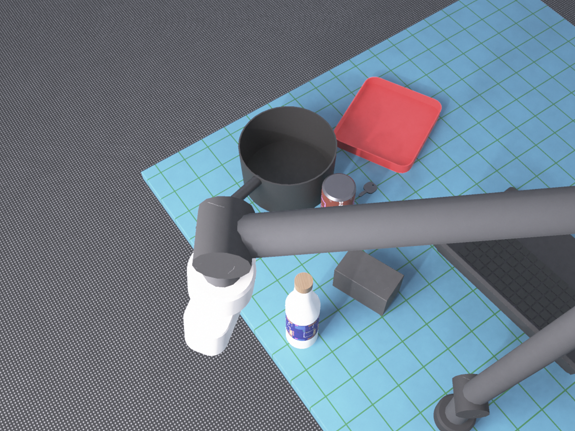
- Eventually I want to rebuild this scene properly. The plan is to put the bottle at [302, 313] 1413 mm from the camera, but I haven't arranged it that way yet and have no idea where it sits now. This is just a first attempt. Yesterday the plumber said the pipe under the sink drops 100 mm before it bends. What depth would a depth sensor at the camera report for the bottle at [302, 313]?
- I'd estimate 1106 mm.
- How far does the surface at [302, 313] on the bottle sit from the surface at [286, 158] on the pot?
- Straight line: 453 mm.
